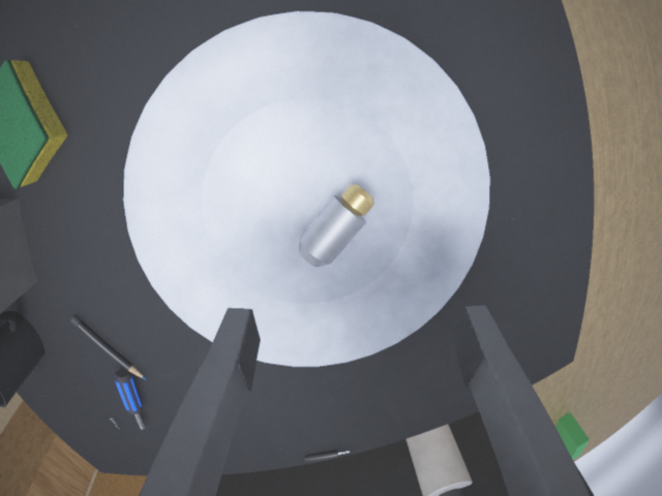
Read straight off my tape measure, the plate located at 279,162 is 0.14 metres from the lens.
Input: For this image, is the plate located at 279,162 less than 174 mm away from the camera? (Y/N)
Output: Y
